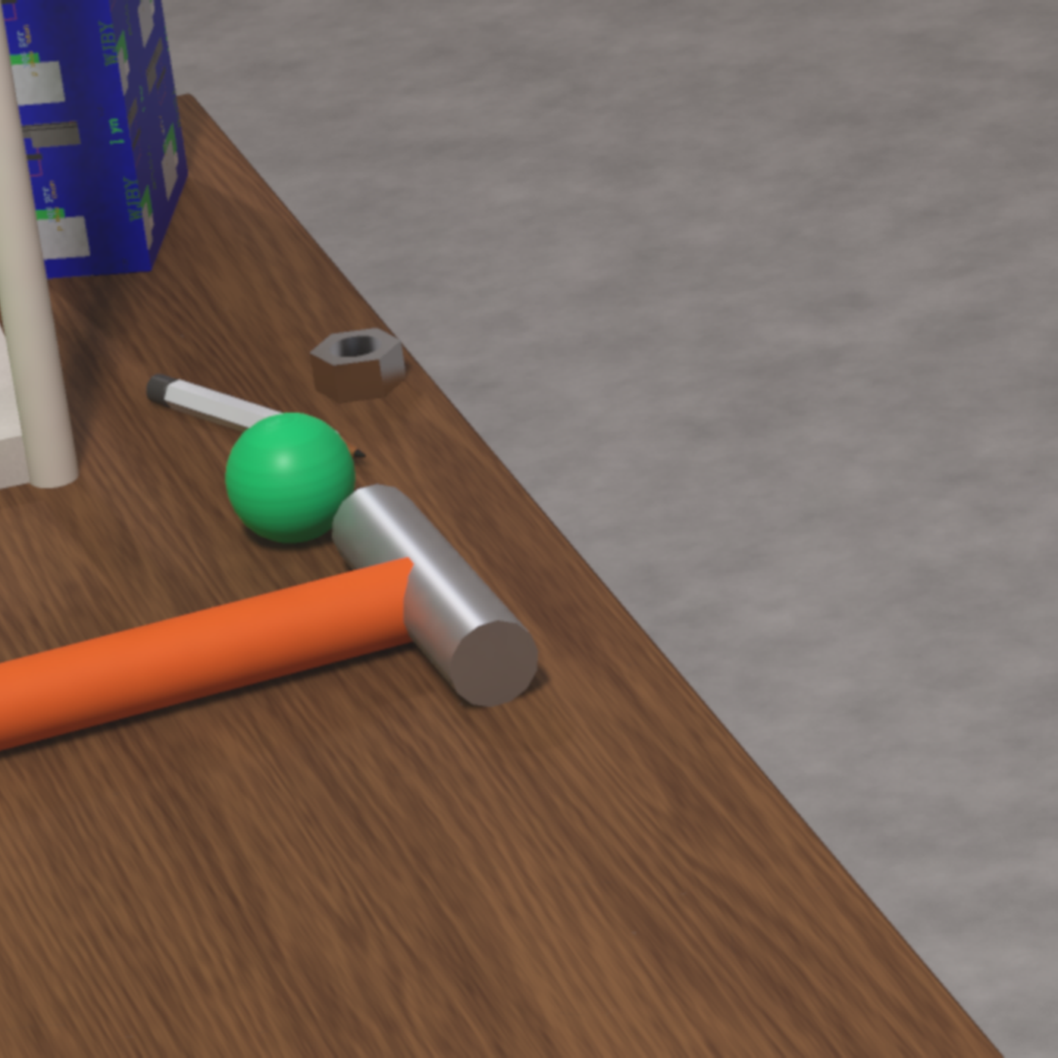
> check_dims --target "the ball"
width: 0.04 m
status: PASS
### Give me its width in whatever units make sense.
0.04 m

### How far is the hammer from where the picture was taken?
2.03 m

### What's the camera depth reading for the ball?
2.13 m

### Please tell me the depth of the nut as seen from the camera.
2.25 m

